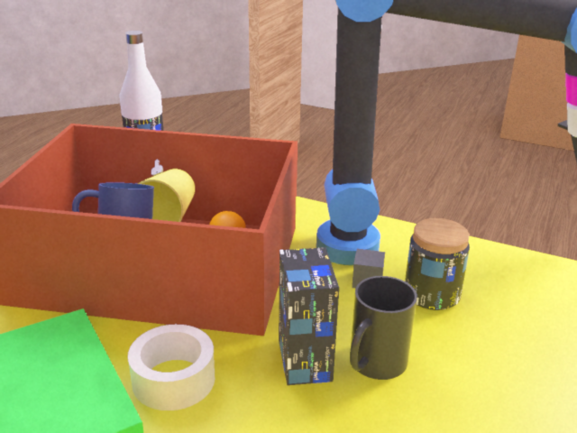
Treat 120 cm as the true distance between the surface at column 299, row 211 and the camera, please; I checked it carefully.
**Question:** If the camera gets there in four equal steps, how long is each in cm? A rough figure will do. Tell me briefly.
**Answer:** Going by the figure you gave, it's 30 cm.

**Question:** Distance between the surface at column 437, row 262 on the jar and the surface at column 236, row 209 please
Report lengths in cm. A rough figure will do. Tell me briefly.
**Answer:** Straight line: 38 cm.

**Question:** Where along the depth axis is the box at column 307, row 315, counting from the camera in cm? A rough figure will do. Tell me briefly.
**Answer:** 77 cm.

